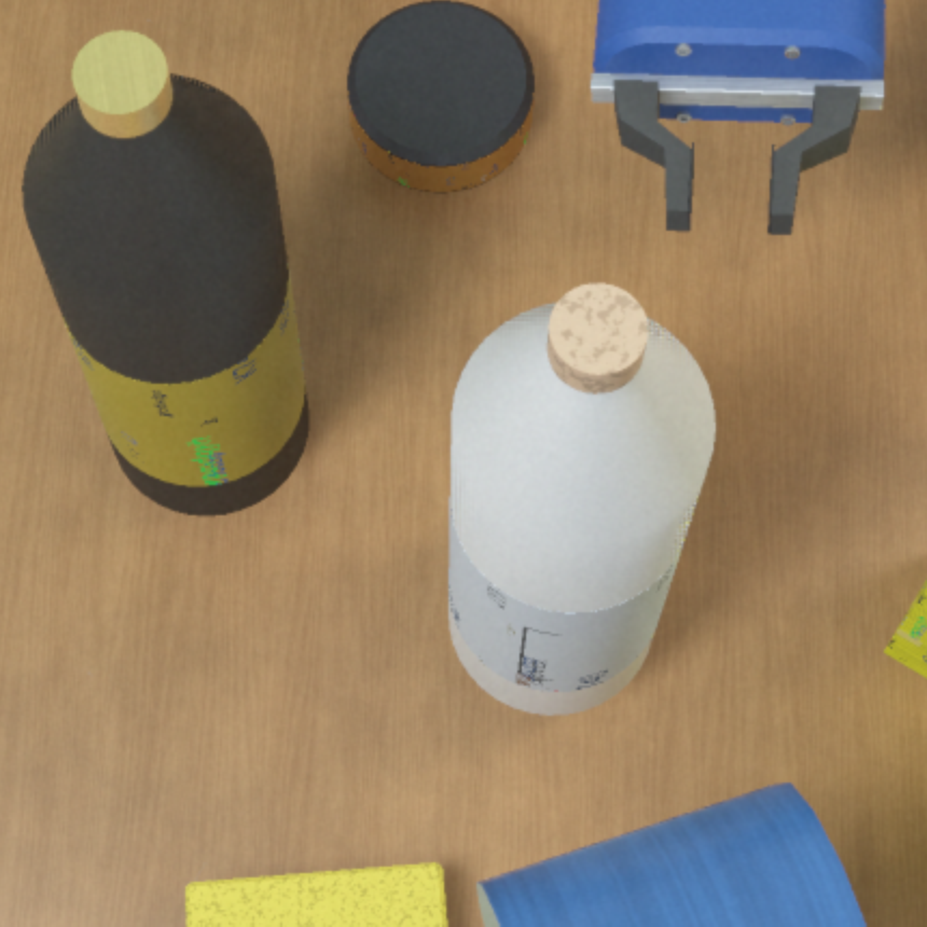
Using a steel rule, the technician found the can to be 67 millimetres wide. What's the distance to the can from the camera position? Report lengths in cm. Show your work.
Physical size ≈ 6.7 cm (from the question)
Opposite edges: (348, 95), (533, 95)
Apparent size = 533 - 348 = 185 px
Focal length ≈ 2320 px
Distance from the camera = focal length × physical size / apparent size = 2320 × 6.7 / 185 = 84.0 cm
